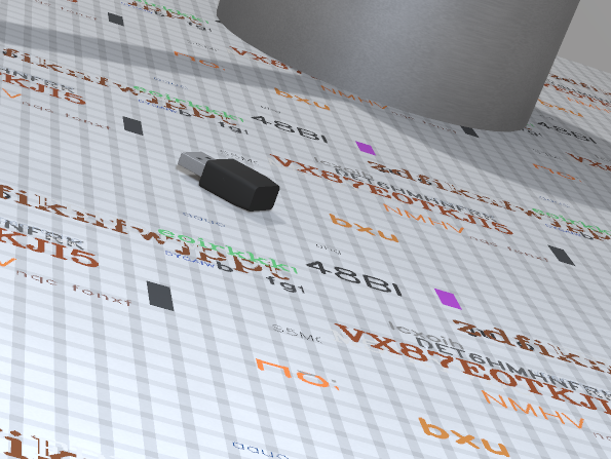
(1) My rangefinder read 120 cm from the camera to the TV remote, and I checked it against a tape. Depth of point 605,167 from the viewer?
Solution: Maybe 92.8 cm.
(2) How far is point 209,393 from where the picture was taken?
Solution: 48.5 cm.
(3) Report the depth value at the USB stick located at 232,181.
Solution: Approximately 64.7 cm.
